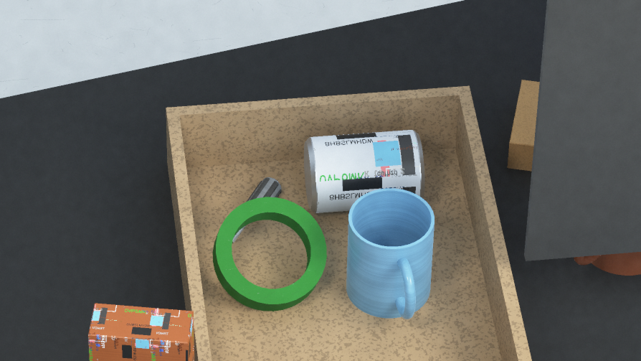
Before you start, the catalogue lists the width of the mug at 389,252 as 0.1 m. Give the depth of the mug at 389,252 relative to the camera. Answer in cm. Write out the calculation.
Actual span ≈ 10.0 cm (as stated)
Edges: (348, 250), (431, 255)
Span in the image = √((431 - 348)² + (255 - 250)²) = 83 px
Focal length ≈ 3180 px
Distance from the camera = focal length × actual span / span in the image = 3180 × 10.0 / 83 = 383.1 cm
